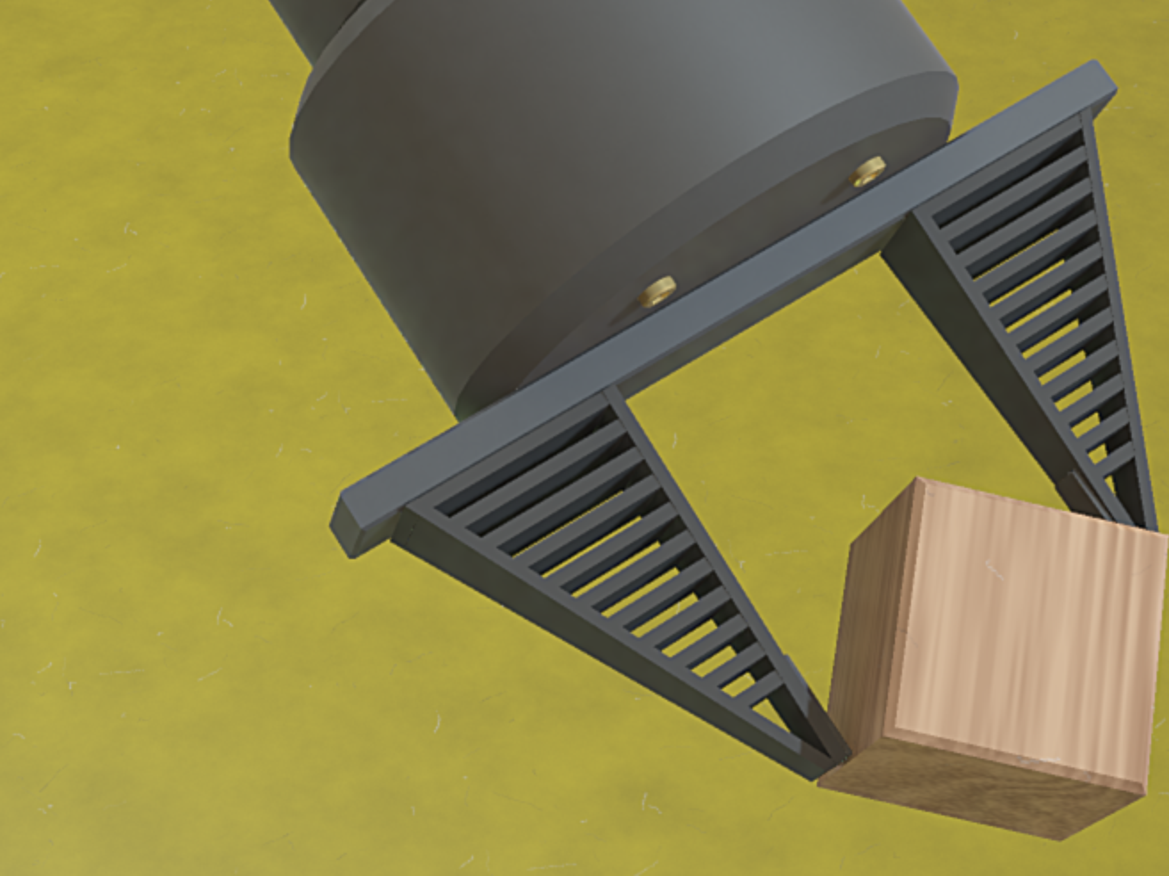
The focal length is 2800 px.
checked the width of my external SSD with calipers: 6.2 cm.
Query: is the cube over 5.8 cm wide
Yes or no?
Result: No.
